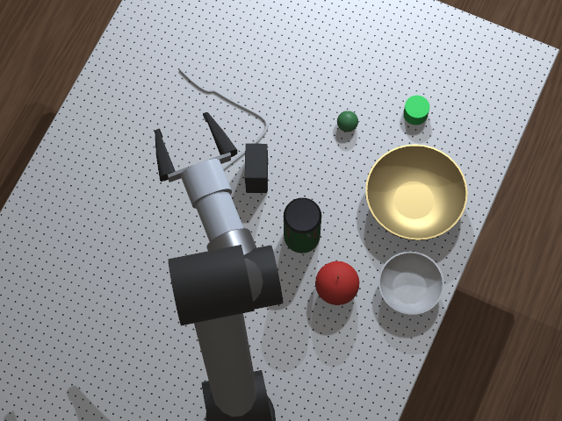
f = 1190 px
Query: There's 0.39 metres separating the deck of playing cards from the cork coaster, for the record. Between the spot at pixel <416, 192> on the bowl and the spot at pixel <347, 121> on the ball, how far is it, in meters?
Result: 0.18
